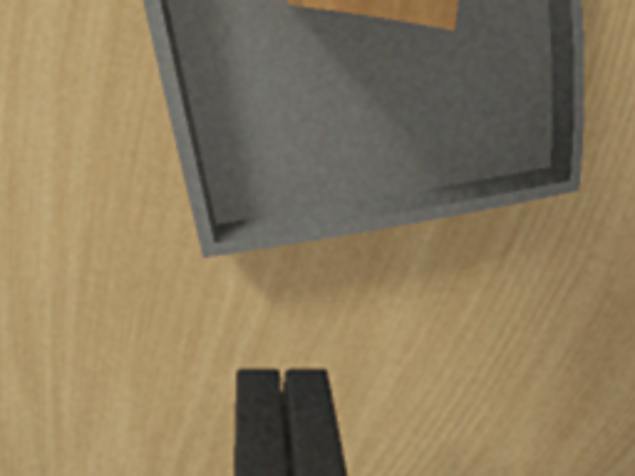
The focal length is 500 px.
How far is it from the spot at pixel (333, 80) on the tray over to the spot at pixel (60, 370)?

0.145 m

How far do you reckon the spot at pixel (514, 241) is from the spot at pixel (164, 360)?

0.131 m

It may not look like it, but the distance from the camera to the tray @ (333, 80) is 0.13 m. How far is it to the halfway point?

0.065 m

